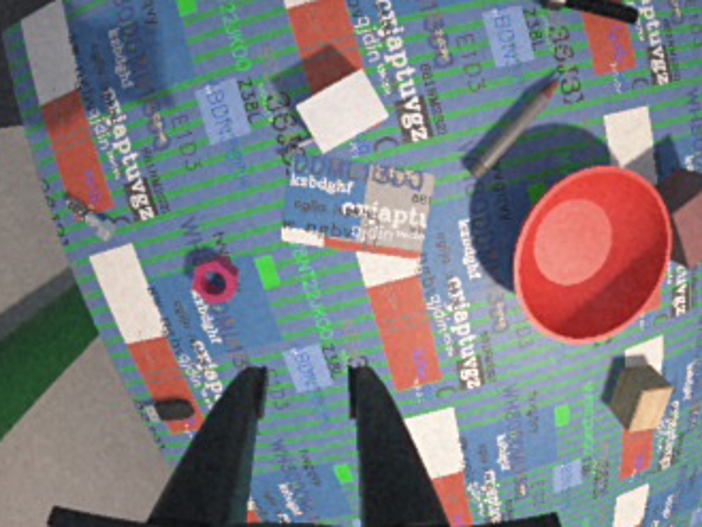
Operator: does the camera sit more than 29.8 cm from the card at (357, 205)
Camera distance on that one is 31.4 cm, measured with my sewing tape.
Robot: Yes
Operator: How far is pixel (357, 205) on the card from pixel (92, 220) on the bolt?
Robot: 18.8 cm
